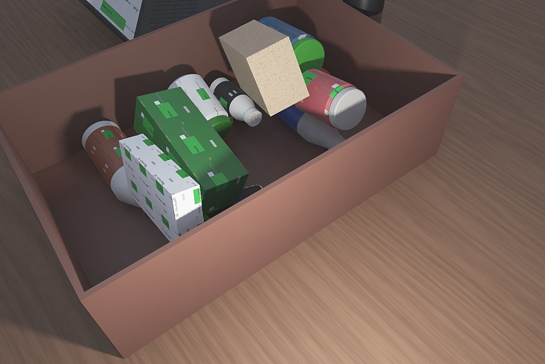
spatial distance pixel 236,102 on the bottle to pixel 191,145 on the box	17 cm
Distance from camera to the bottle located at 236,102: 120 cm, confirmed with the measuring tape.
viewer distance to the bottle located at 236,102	120 cm
